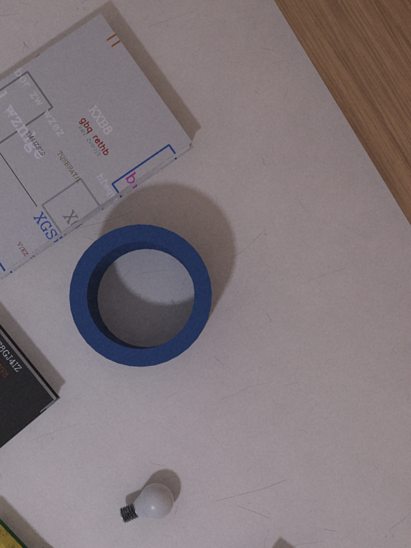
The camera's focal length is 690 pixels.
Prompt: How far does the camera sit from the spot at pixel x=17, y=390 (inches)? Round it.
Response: around 20 in

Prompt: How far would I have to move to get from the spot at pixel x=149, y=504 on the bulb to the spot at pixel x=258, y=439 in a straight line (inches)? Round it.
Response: around 4 in

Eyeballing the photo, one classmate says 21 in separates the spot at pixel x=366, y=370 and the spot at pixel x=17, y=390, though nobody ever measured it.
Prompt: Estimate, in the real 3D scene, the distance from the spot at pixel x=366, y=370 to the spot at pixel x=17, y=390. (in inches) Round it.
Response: around 10 in

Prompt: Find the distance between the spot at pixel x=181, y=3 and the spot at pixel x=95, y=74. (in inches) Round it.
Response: around 4 in

